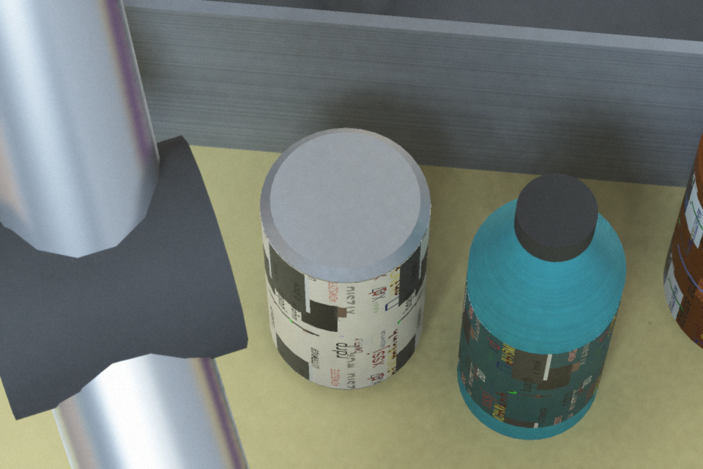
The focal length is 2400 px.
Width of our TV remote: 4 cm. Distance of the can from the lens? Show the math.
Real size ≈ 6.4 cm
Edges: (264, 259), (427, 259)
Size in pixels = 427 - 264 = 163 px
Distance = focal length · real size / size in pixels = 2400 · 6.4 / 163 = 94.2 cm
